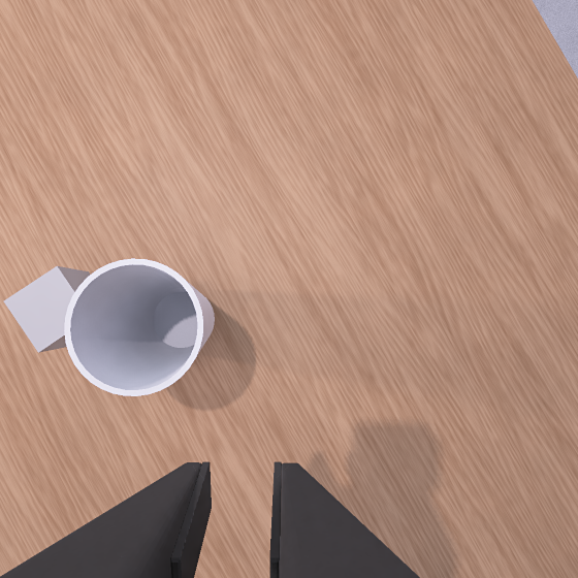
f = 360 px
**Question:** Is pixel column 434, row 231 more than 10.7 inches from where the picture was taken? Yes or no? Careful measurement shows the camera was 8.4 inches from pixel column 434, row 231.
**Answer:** no

